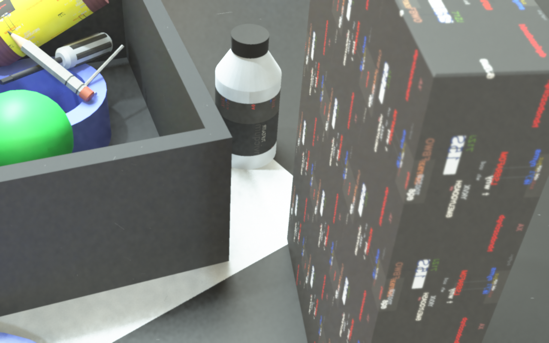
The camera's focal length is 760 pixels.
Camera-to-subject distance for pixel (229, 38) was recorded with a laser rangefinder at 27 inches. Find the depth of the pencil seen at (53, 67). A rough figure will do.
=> Around 21 inches
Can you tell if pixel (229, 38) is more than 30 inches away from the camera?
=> No
